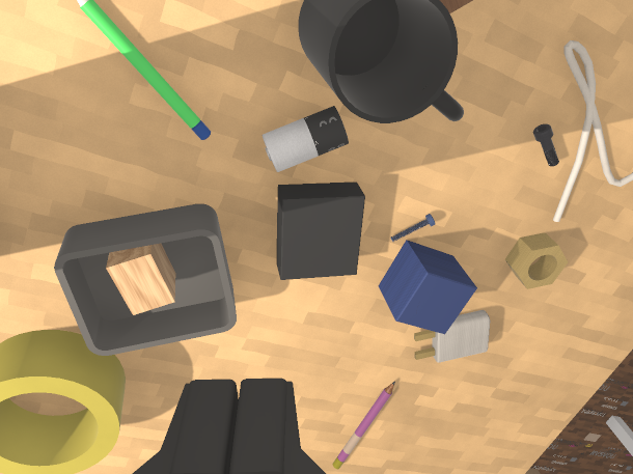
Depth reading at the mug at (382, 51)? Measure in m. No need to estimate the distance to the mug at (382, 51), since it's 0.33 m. 0.33 m.
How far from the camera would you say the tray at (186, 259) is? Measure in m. Approximately 0.38 m.
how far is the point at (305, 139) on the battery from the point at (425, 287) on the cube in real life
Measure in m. Approximately 0.13 m.
